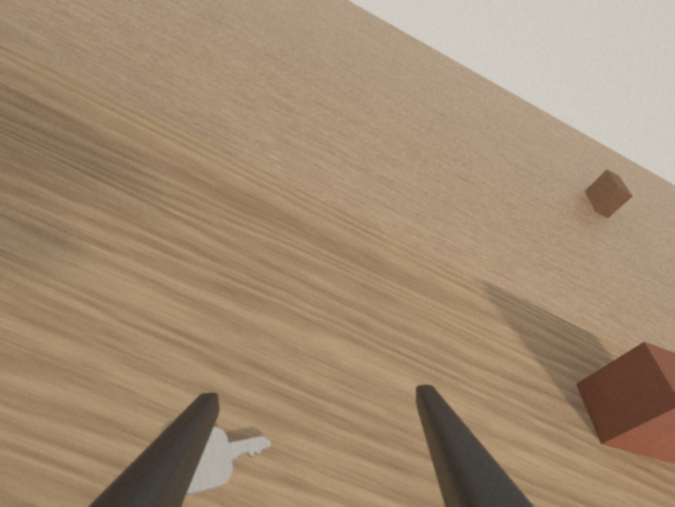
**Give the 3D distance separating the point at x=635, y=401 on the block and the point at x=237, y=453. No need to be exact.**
approximately 25 cm

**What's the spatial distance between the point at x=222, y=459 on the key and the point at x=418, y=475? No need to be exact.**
approximately 10 cm

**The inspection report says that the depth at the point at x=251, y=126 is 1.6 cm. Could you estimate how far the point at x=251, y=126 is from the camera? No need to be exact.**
I think there's been a mix-up: it looks like 179 cm, not 1.6 cm.

